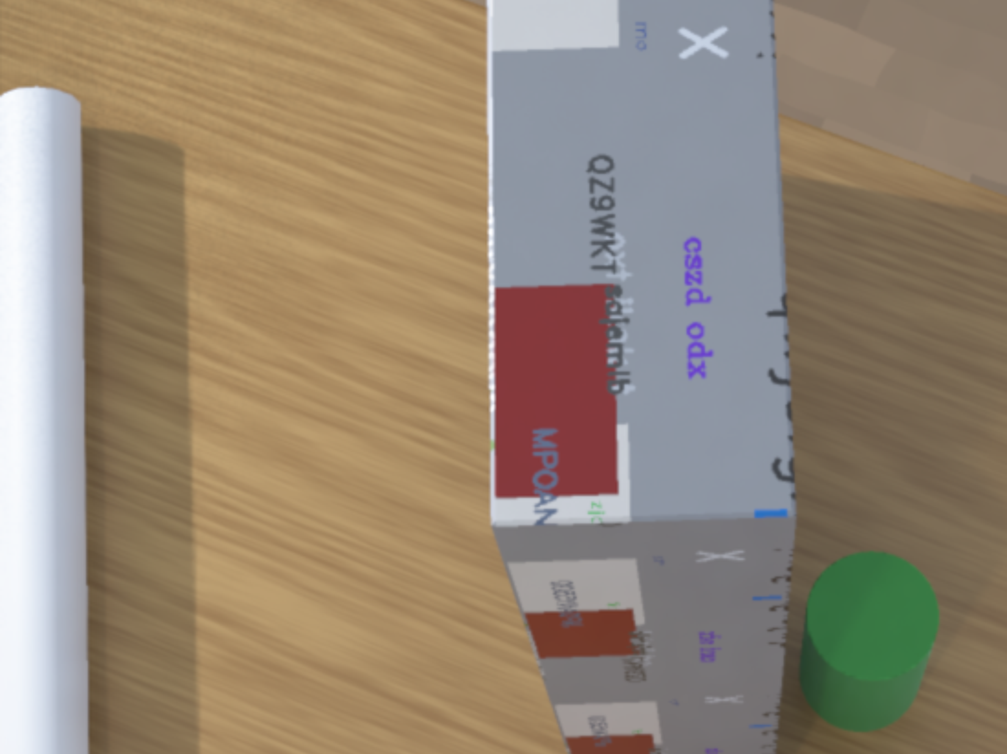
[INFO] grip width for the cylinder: 3.3 cm.
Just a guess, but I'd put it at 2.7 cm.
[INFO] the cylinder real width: 3.3 cm.
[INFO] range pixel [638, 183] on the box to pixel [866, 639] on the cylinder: 22 cm.
